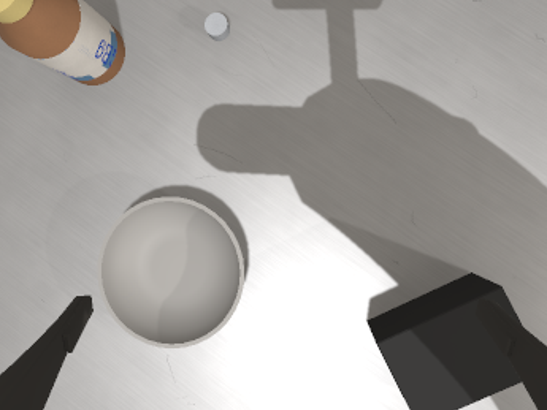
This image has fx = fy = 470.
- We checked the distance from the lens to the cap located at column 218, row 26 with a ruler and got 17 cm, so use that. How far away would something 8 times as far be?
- Going by the figure you gave, it's 136 cm.
